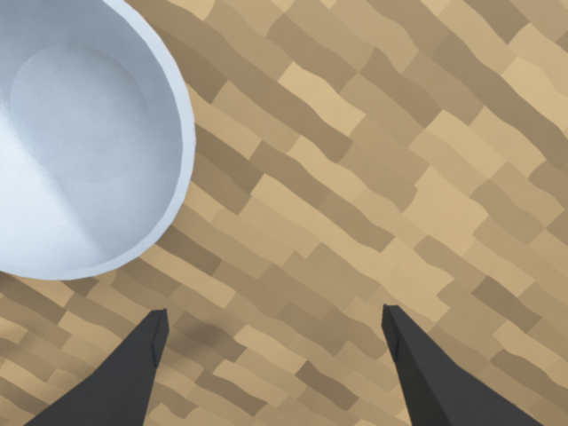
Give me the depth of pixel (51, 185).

Roughly 16.2 cm.

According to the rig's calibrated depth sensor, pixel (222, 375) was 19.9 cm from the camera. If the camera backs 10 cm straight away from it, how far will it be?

29.9 cm.

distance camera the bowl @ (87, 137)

Roughly 15.9 cm.

